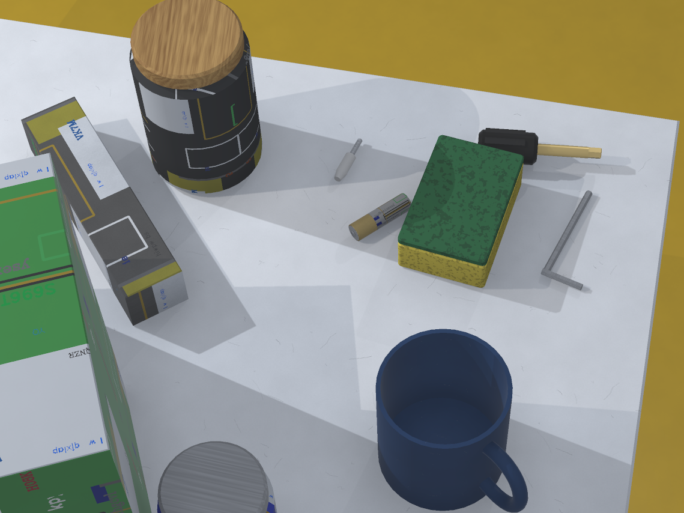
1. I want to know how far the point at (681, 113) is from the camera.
~209.6 cm
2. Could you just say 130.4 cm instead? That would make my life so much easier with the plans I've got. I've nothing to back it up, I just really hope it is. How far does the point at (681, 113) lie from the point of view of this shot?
~209.6 cm
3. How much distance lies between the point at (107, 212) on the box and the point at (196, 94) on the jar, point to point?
~11.7 cm
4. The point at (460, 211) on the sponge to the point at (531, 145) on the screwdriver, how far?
~9 cm
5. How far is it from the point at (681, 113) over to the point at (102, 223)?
~120.3 cm
